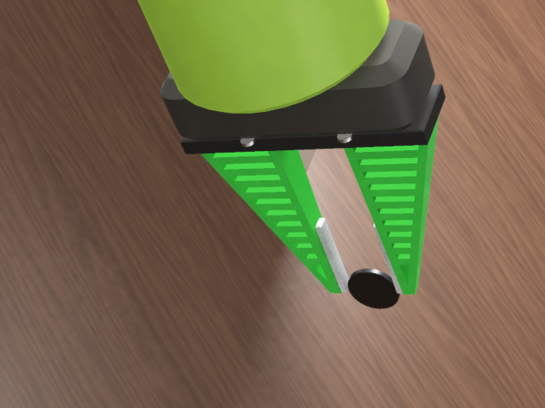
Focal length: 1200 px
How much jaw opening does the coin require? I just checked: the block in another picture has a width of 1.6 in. roughly 0.8 in
